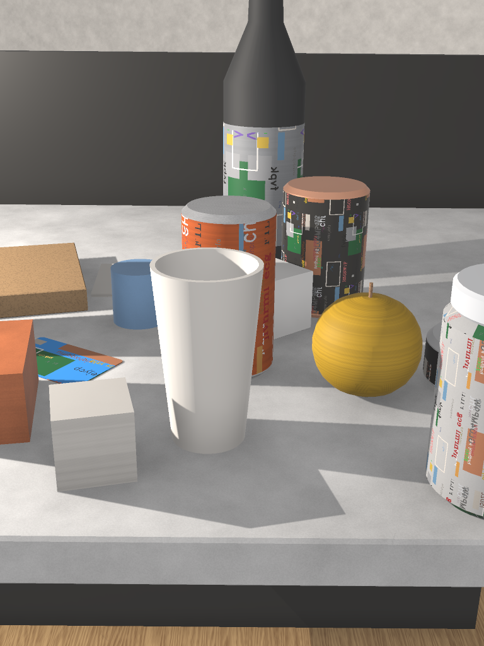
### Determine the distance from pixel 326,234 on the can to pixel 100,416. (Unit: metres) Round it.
Approx. 0.29 metres

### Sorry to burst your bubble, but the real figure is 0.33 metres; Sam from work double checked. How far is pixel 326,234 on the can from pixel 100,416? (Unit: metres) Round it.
0.33 metres

